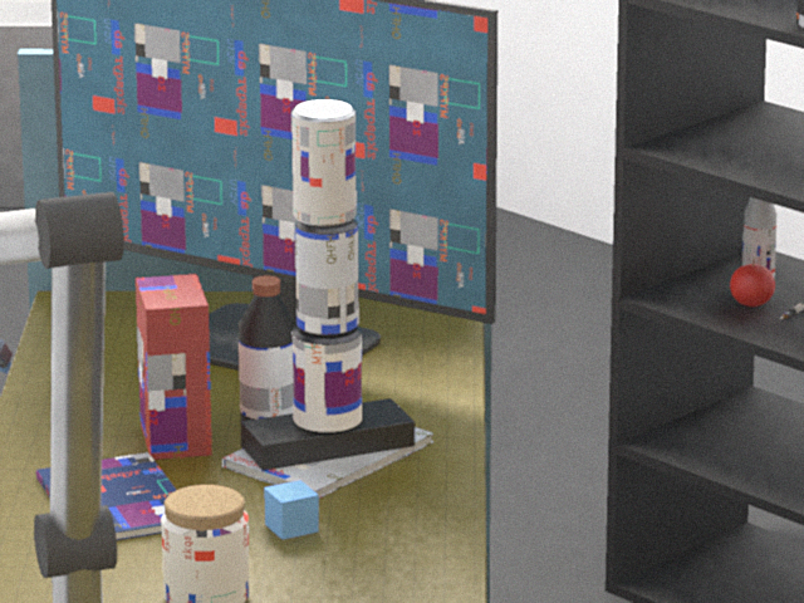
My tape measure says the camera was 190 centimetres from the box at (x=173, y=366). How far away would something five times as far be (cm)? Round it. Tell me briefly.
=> That comes to 950 centimetres.
